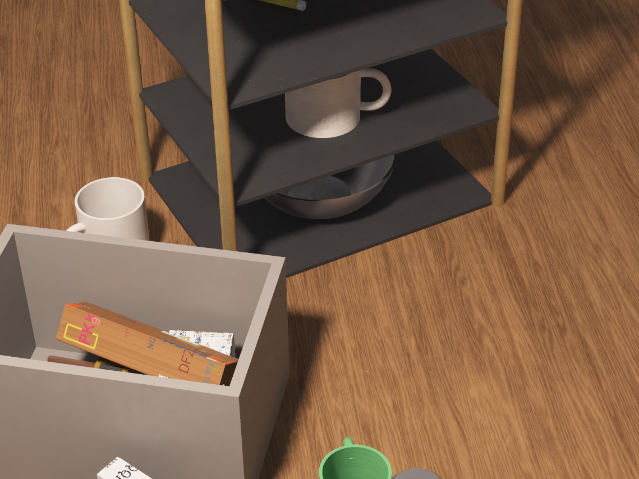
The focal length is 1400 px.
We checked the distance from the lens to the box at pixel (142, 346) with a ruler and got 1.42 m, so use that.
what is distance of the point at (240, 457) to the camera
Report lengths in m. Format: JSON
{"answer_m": 1.32}
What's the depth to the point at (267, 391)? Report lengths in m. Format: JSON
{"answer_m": 1.41}
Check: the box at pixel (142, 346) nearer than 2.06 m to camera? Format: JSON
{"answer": true}
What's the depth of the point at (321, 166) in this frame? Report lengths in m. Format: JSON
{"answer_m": 1.6}
